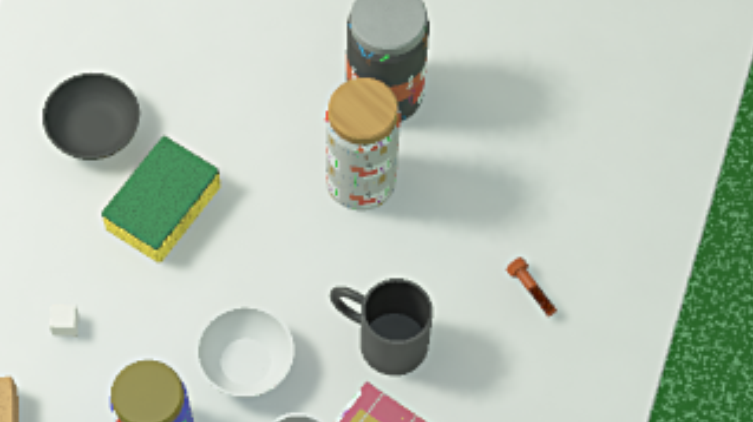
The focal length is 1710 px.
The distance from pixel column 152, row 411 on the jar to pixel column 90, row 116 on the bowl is 0.37 m.
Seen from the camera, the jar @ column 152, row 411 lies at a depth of 1.49 m.
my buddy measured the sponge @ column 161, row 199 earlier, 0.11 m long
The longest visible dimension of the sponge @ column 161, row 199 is 0.11 m.
